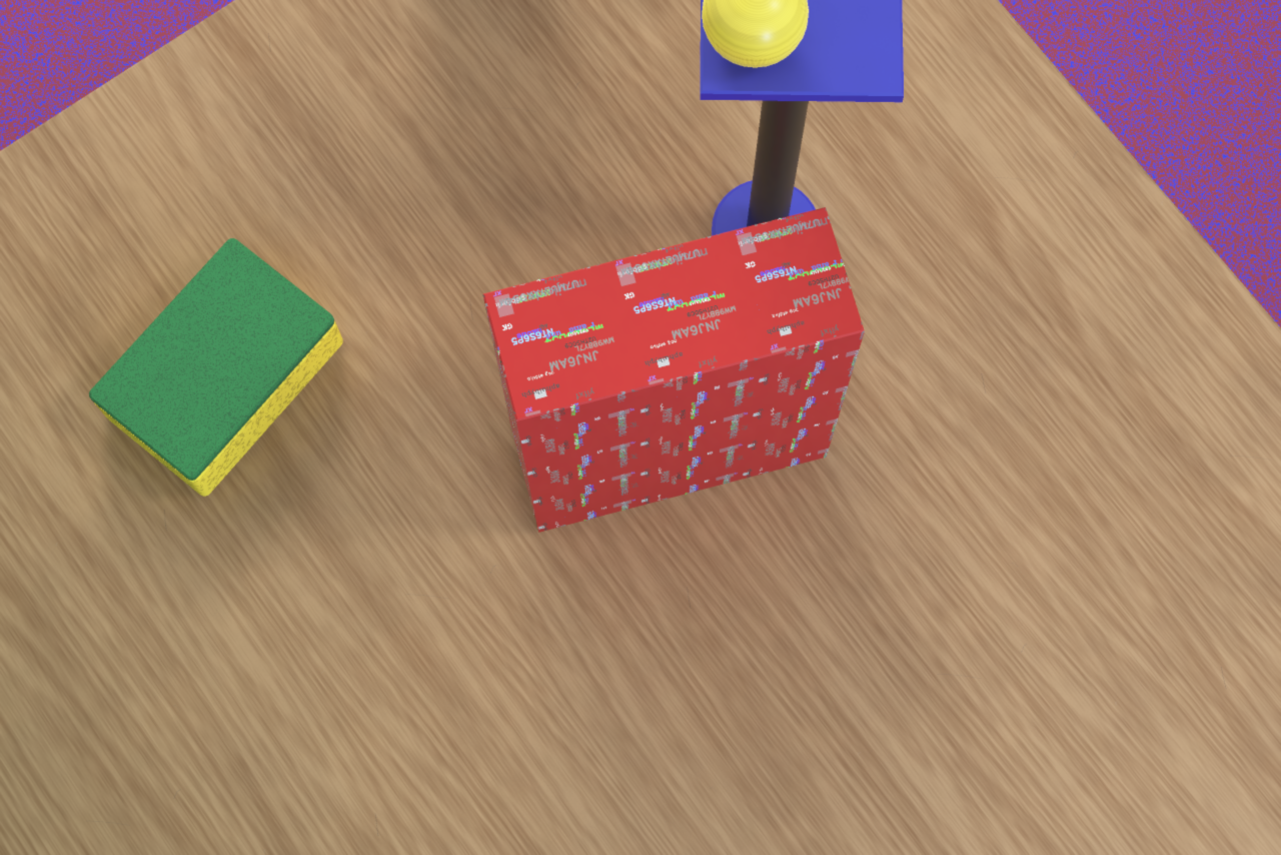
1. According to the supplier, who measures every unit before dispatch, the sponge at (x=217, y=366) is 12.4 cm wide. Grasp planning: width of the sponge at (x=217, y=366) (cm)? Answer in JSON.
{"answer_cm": 12.4}
